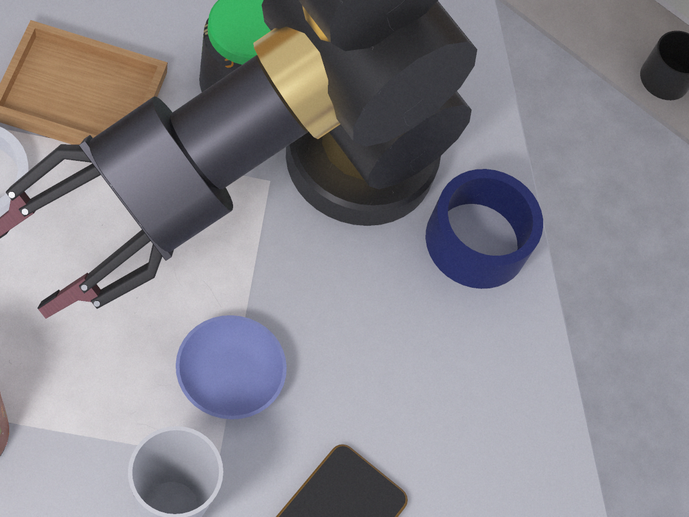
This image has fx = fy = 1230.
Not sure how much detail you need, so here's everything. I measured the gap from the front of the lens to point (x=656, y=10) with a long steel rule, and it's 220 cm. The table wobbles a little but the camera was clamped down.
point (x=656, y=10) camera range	220 cm.
